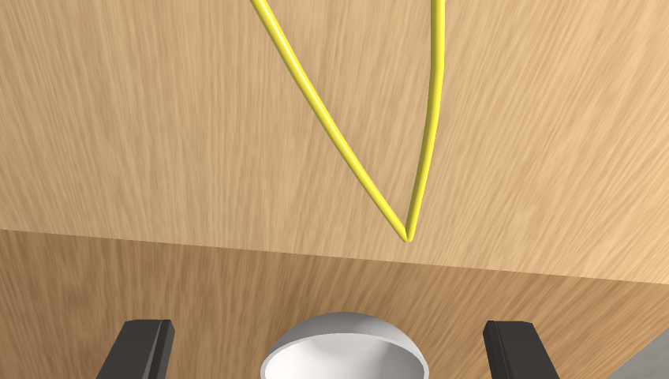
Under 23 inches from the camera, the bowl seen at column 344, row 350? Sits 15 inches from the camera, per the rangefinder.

Yep

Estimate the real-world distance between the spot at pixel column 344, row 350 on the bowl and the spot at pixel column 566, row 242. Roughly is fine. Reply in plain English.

Straight line: 7 inches.

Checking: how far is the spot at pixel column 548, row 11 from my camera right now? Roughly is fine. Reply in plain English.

8 inches from the camera.

